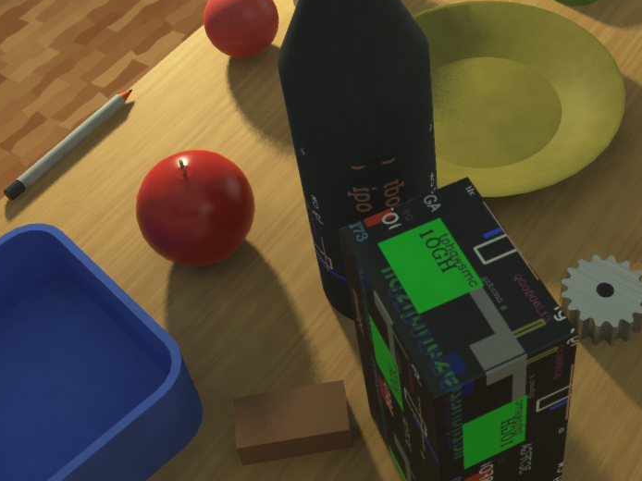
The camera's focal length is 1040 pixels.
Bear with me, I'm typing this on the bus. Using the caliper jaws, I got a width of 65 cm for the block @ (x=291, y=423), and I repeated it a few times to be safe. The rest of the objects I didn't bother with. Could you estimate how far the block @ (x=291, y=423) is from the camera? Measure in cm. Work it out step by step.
65 cm can't be right, so I'll go by the picture.
Real size ≈ 3.6 cm
Edge pixels: (285, 390), (296, 455)
Size in the image = √((296 - 285)² + (455 - 390)²) = 66 px
Depth = focal length × real size / size in the image = 1040 × 3.6 / 66 = 56.7 cm
